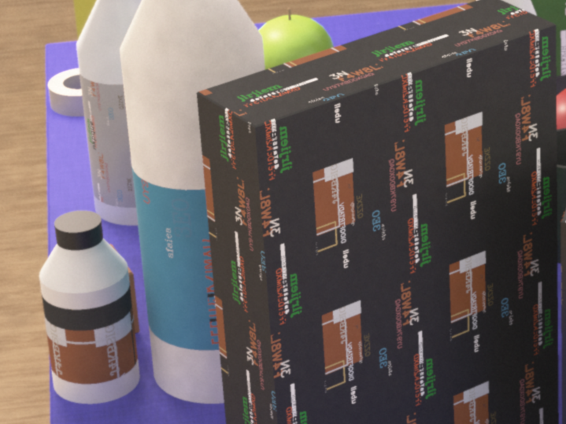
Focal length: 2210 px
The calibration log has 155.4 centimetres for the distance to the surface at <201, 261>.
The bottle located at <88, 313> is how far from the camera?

about 158.4 centimetres

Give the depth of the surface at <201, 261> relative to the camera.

155.4 centimetres

